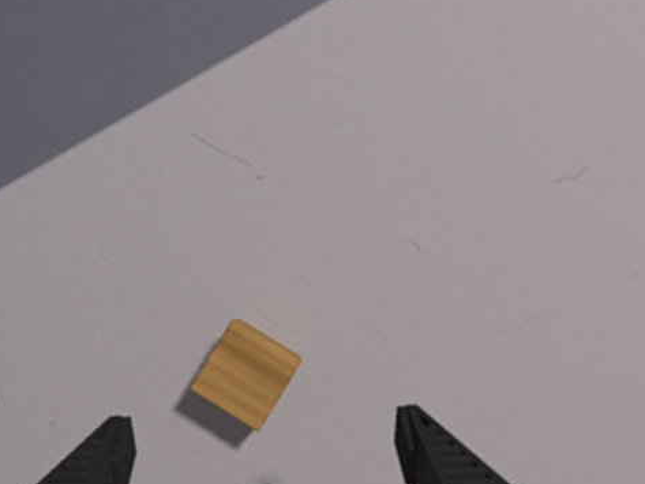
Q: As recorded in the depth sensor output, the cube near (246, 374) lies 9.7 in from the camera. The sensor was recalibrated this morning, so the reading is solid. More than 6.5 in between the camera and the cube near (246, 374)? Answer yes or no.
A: yes
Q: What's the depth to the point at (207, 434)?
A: 10.8 in
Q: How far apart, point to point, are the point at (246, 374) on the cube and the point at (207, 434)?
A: 1.9 in
